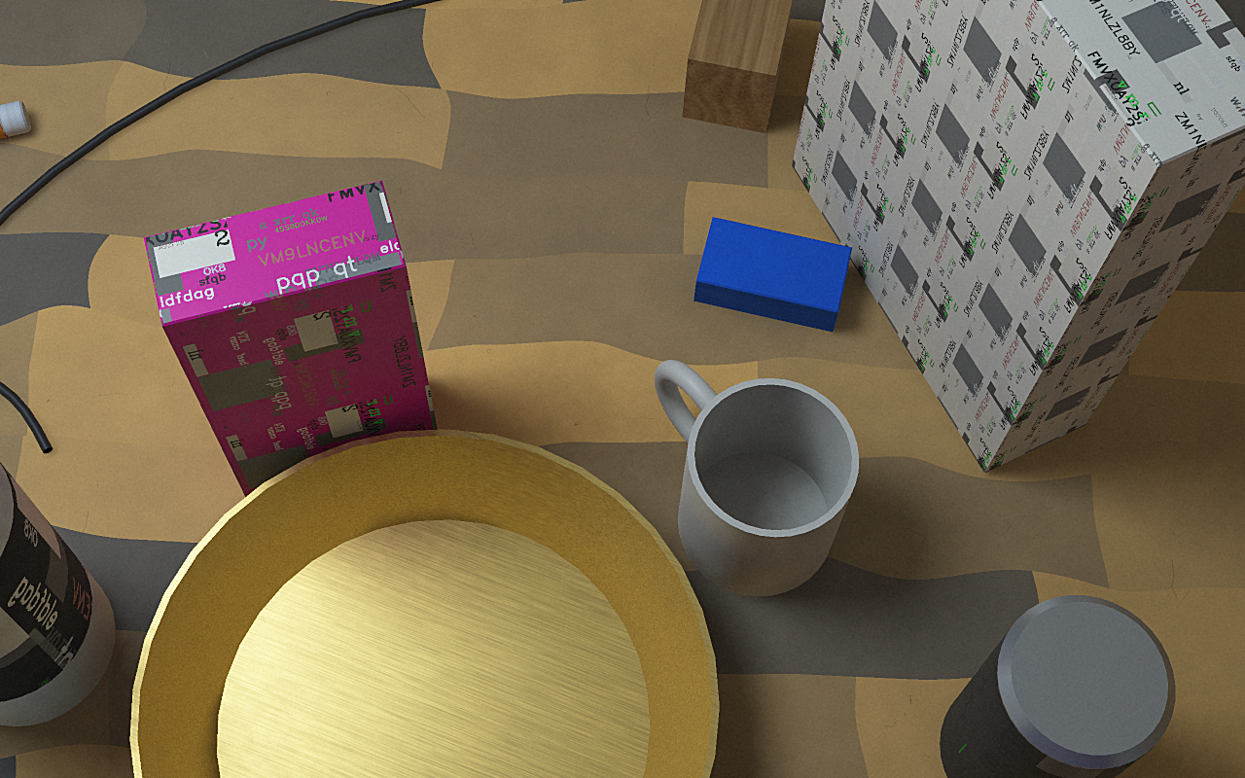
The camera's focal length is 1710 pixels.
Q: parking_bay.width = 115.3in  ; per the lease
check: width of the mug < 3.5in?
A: yes
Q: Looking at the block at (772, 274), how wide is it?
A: 1.6in
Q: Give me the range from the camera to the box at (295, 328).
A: 25.8in
